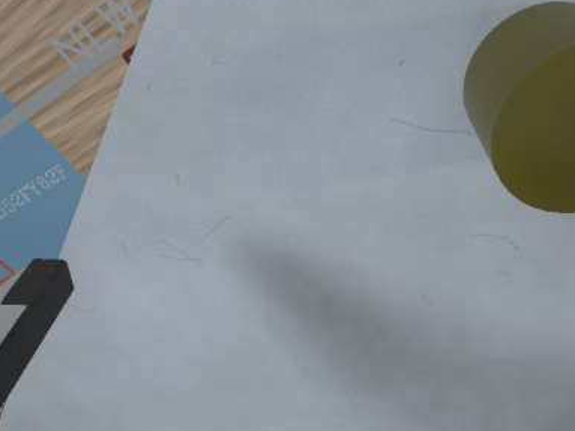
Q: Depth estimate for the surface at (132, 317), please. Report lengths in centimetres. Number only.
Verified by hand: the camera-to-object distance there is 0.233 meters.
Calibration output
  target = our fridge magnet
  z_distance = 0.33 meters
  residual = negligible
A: 23.3
